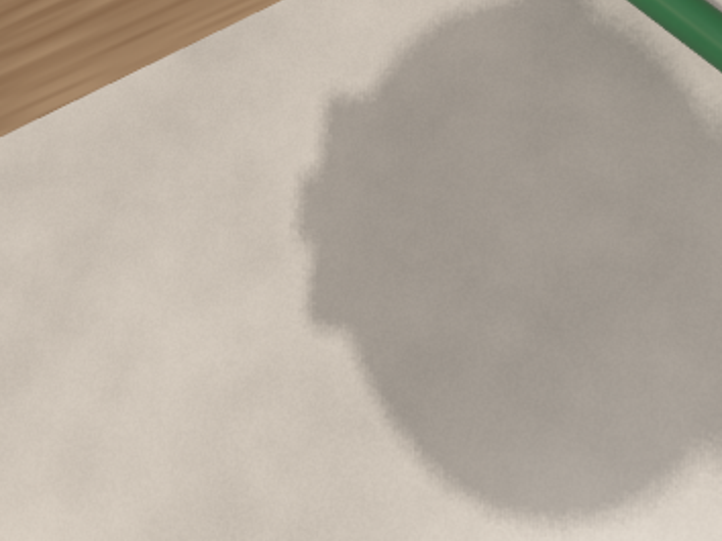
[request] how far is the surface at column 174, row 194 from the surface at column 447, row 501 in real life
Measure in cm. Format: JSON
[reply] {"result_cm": 10.5}
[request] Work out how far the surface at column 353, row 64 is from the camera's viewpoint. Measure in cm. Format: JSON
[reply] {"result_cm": 24}
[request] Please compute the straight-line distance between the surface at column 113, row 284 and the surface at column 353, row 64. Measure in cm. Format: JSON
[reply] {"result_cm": 8.4}
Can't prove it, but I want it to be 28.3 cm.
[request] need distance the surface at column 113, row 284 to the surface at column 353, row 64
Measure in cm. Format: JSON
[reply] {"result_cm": 8.4}
